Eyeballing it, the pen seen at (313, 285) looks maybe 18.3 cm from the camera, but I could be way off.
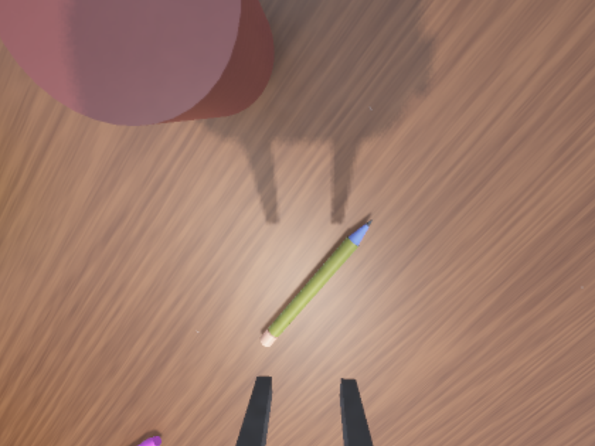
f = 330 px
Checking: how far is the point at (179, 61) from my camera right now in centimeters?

Roughly 8 cm.

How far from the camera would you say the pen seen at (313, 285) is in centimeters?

Roughly 18.4 cm.

